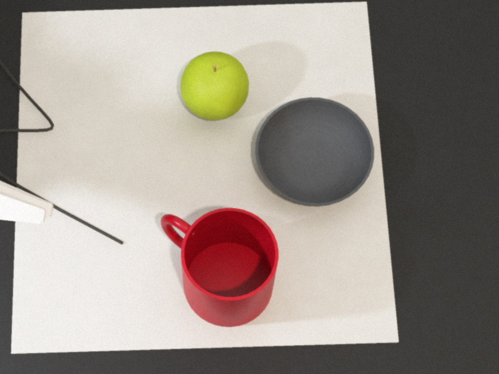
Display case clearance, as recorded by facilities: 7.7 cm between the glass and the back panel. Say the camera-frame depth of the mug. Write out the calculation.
Real size: about 9.3 cm
Edges: (183, 276), (277, 244)
Apparent size = sqrt((277 - 183)^2 + (276 - 244)^2) = 99 px
Focal length: about 1080 px
Distance from the camera = focal length * real size / apparent size = 1080 * 9.3 / 99 = 101.5 cm
